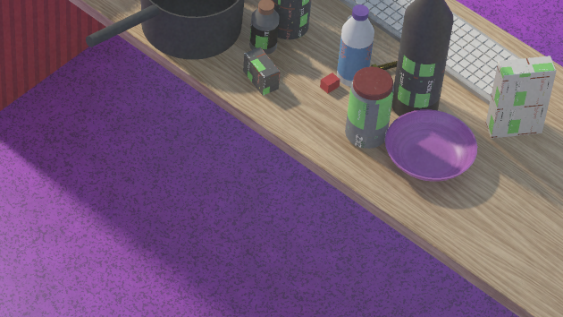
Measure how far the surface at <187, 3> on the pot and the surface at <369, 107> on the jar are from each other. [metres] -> 0.5 m.
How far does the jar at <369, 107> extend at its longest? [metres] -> 0.16 m.
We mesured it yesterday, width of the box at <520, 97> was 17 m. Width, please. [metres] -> It looks closer to 0.11 m, so I'd double-check that 17 m.
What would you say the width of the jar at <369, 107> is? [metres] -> 0.08 m.
